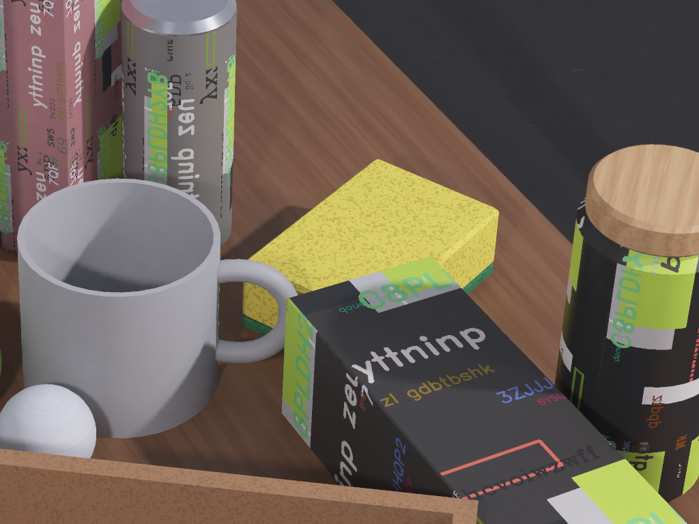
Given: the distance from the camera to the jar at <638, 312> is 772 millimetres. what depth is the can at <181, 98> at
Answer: 883 millimetres from the camera.
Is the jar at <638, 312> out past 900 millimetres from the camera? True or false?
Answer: false
